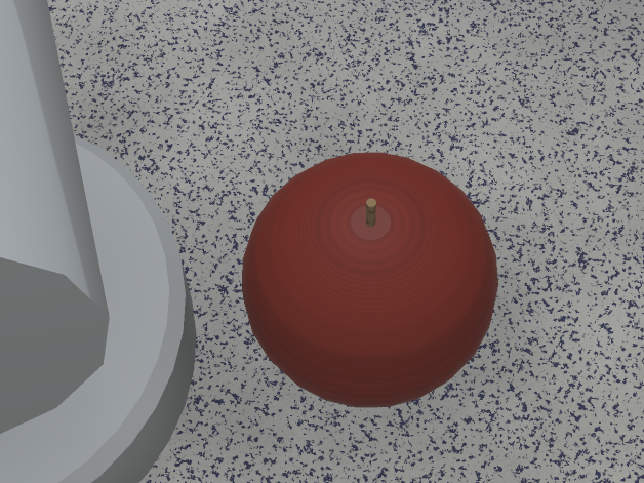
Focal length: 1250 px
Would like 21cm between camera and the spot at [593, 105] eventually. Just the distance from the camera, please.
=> Somewhere near 41.3cm.
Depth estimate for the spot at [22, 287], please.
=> Its depth is about 23.5cm.
